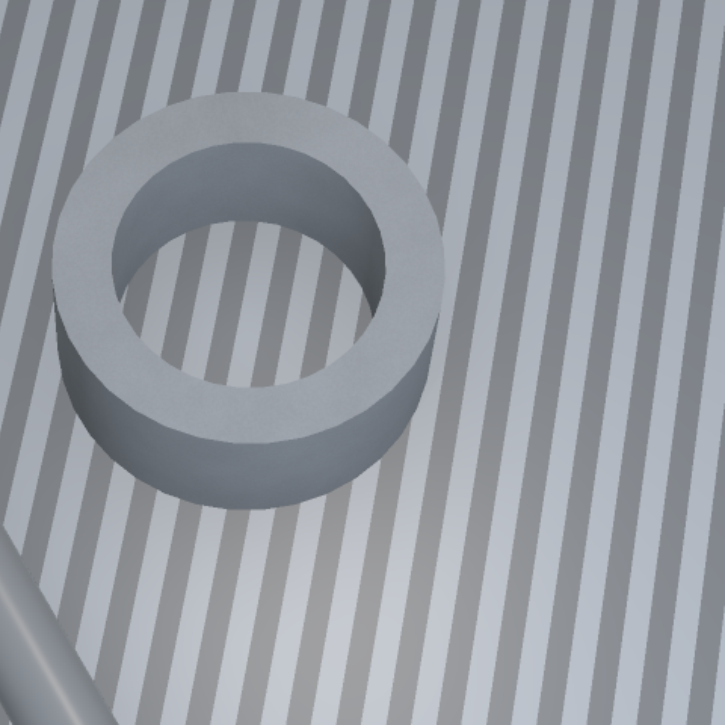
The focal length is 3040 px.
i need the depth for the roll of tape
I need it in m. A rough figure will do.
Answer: Looks like 0.88 metres.
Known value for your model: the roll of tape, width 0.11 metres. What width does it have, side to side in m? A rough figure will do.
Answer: 0.11 metres
